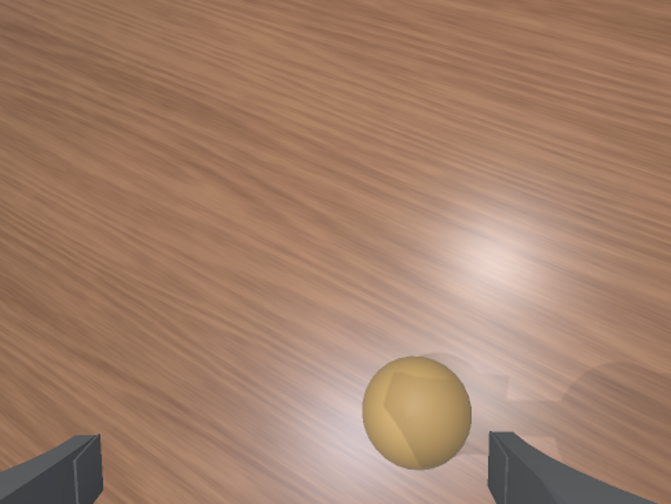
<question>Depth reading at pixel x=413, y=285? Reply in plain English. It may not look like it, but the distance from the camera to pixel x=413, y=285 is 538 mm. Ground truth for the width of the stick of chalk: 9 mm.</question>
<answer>538 mm from the camera.</answer>
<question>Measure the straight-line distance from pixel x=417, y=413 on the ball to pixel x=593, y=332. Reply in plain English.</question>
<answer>185 mm</answer>
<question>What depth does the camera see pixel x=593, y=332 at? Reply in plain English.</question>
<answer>That's 485 mm.</answer>
